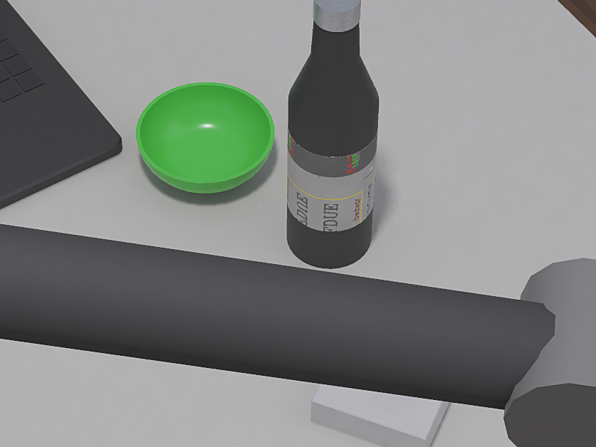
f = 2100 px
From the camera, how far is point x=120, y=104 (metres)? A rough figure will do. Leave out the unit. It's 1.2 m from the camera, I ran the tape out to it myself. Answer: 1.2
